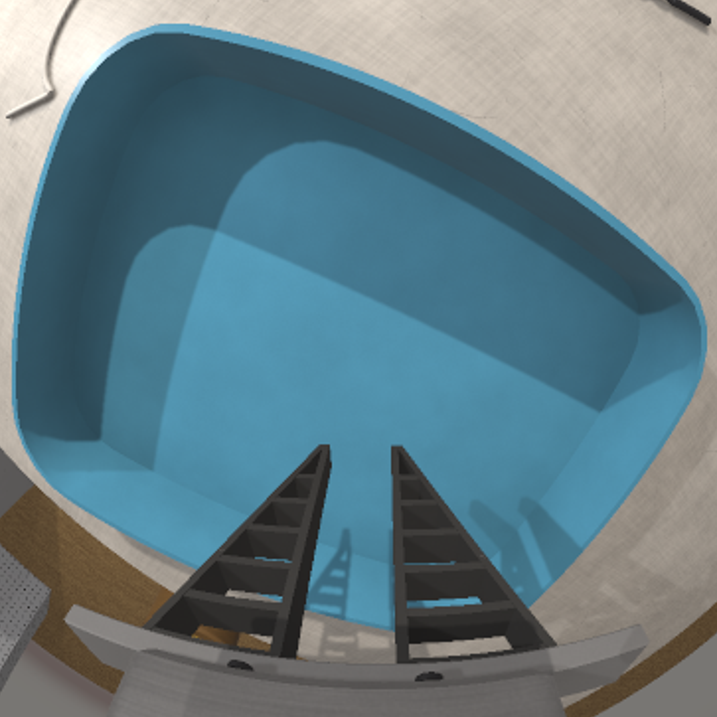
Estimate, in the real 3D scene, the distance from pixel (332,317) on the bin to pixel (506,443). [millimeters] 119
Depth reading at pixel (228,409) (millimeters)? 202
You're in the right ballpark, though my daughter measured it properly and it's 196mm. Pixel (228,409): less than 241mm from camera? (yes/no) yes
